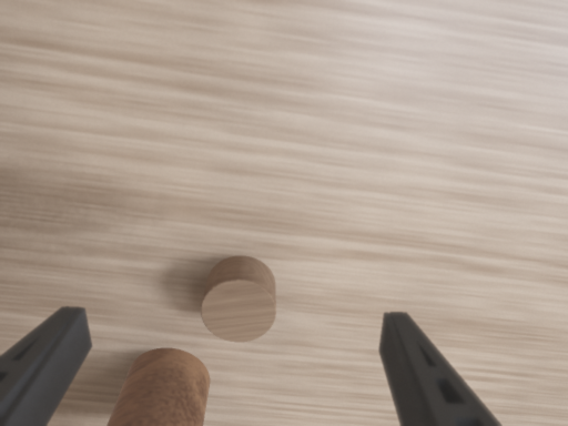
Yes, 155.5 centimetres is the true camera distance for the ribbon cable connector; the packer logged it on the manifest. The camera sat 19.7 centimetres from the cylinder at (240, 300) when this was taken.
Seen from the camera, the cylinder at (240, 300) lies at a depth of 19.7 centimetres.
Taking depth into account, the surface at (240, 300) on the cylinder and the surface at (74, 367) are 9.1 centimetres apart.
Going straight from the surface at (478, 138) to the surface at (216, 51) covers 11.7 centimetres.
